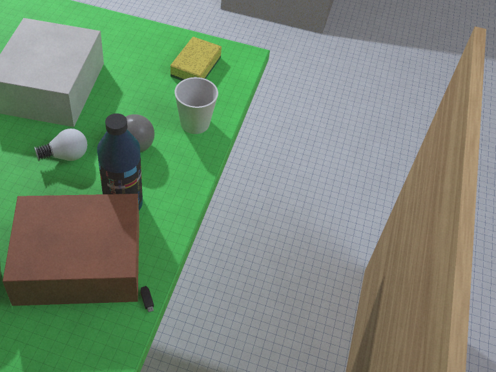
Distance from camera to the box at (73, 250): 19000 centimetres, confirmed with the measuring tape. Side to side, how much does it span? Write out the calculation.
19000 centimetres can't be right, so I'll go by the picture.
Depth ≈ 88.4 cm
Opposite edges: (8, 251), (138, 248)
Span in the image = √((138 - 8)² + (251 - 248)²) = 130 px
Focal length ≈ 640 px
Real span = depth × span in the image / focal length = 88.4 × 130 / 640 = 18.0 cm
